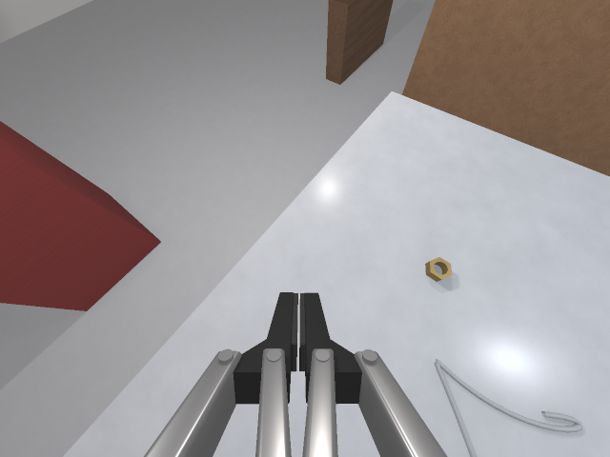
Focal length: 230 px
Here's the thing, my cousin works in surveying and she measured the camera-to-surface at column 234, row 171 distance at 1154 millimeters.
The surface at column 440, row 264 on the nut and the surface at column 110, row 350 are 1115 millimeters apart.
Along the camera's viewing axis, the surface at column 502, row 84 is 405 millimeters out.
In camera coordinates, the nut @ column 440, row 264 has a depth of 276 millimeters.
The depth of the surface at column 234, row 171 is 1154 millimeters.
